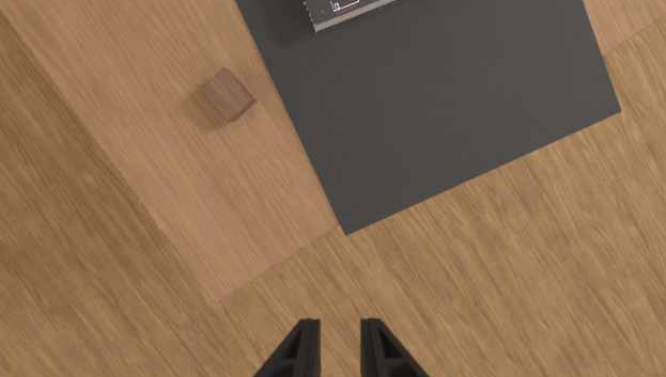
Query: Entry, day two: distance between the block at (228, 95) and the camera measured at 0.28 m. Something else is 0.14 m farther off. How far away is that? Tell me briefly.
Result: That would be 0.42 m.
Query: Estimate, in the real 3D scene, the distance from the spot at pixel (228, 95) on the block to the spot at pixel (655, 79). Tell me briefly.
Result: It comes to 0.972 m.
